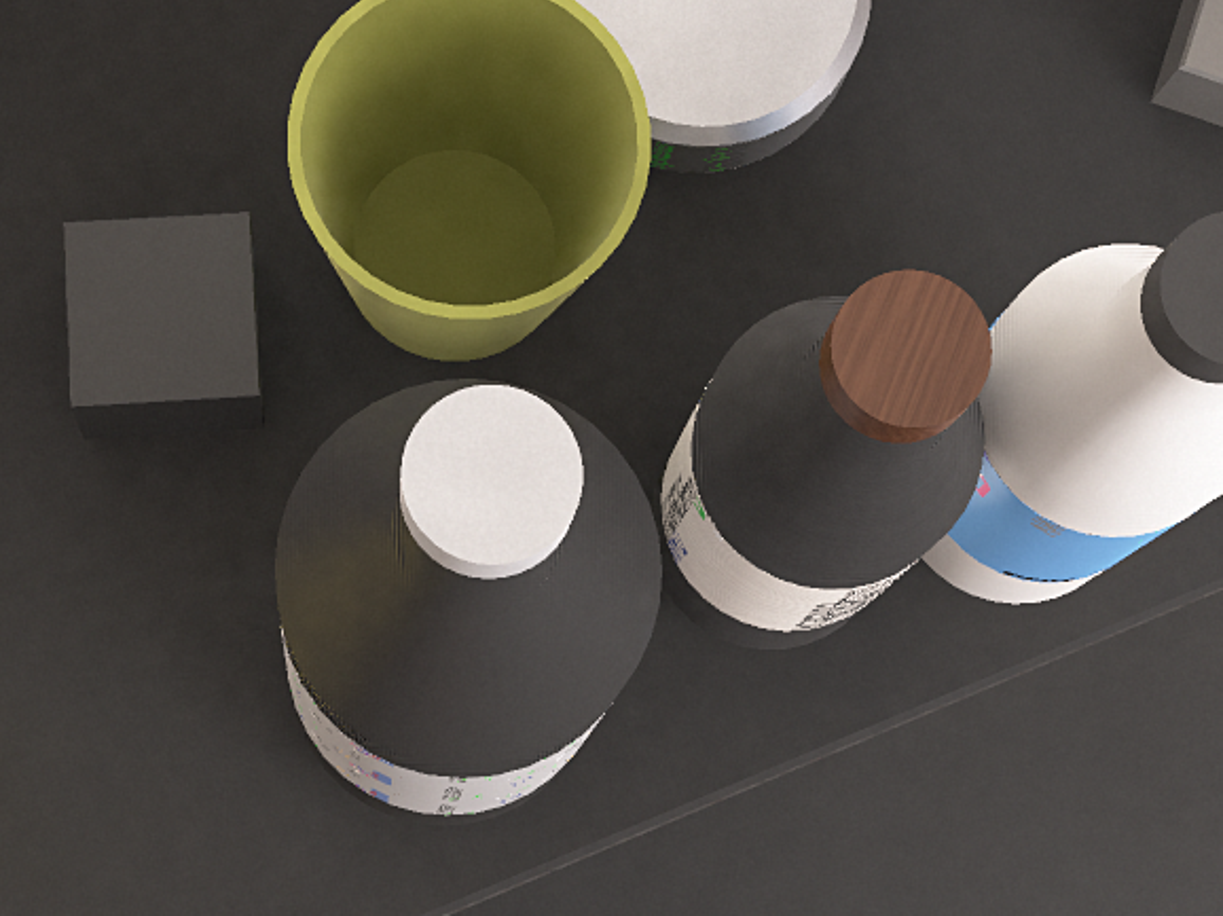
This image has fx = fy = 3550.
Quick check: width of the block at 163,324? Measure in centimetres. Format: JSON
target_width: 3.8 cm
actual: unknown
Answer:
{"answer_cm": 4.5}
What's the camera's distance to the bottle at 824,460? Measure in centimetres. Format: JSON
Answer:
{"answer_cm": 70.8}
